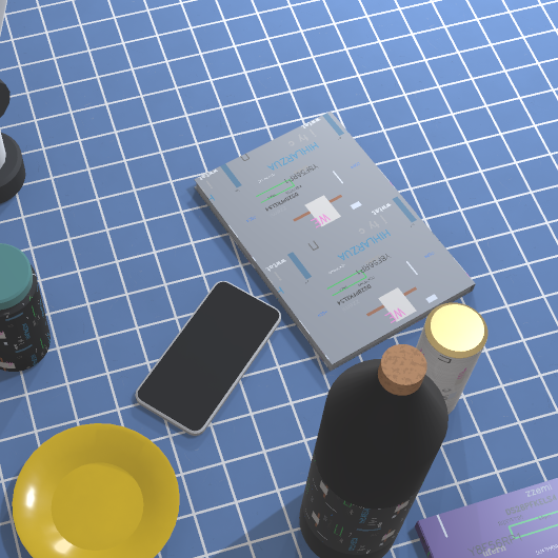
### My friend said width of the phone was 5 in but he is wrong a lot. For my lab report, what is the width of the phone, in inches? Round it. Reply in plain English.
I'd estimate 3 in.

